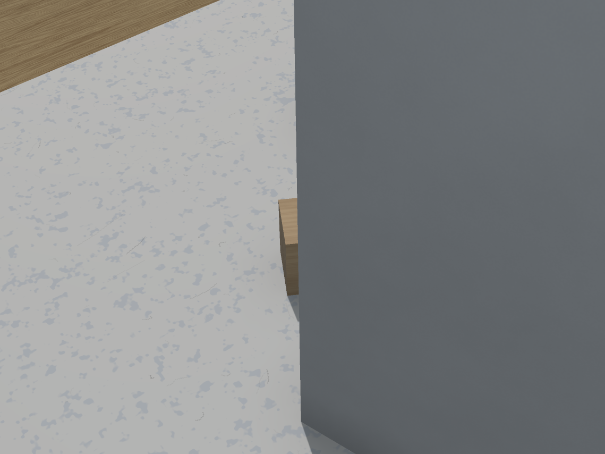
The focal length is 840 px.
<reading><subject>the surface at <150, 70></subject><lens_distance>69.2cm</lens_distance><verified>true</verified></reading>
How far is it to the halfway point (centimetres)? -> Going by the figure you gave, it's 34.6cm.
